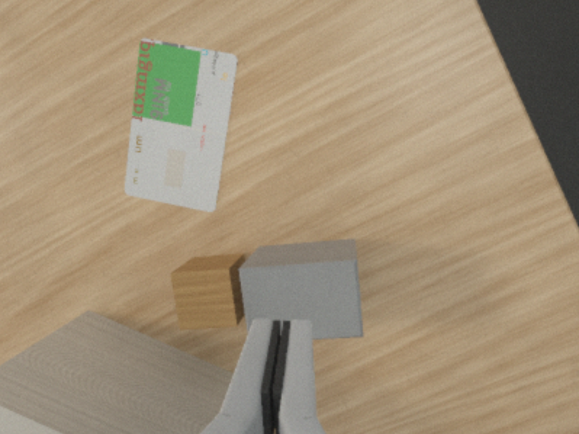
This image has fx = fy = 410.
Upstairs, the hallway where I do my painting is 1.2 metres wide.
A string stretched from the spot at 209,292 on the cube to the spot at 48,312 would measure 0.122 metres.
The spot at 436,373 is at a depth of 0.234 metres.
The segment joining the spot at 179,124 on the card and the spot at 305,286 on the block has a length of 0.115 metres.
